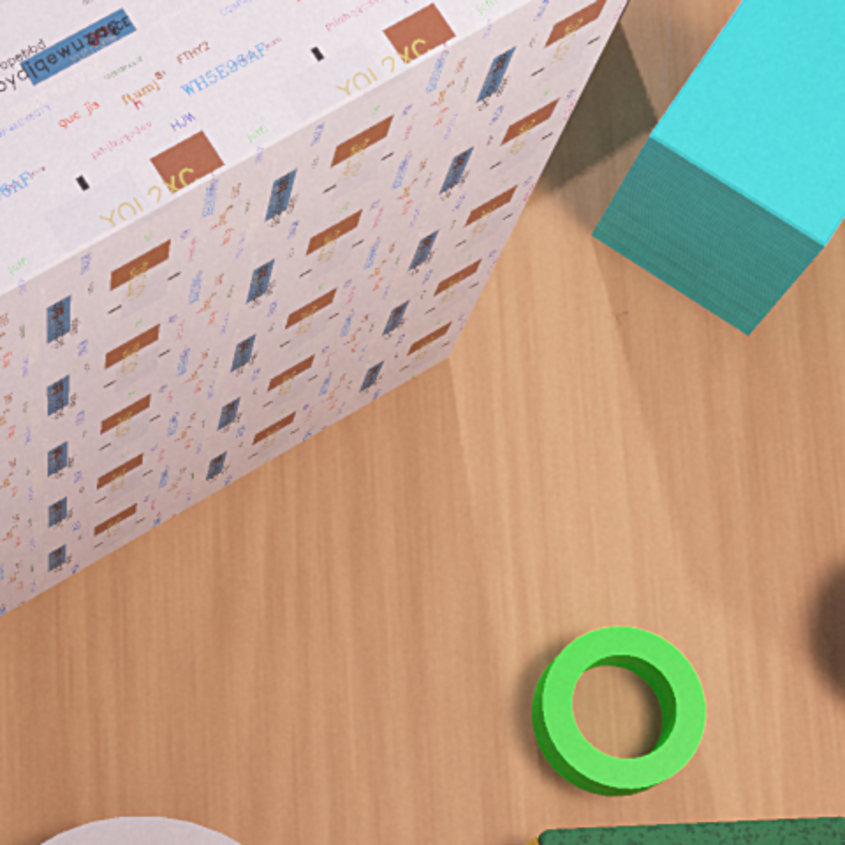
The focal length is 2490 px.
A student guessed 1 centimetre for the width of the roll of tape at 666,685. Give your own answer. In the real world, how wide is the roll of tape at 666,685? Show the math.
Depth ≈ 75.8 cm
Edge pixels: (558, 772), (678, 652)
Size in the image = √((678 − 558)² + (772 − 652)²) = 170 px
Actual size = depth × size in the image ÷ focal length = 75.8 × 170 ÷ 2490 = 5.2 cm
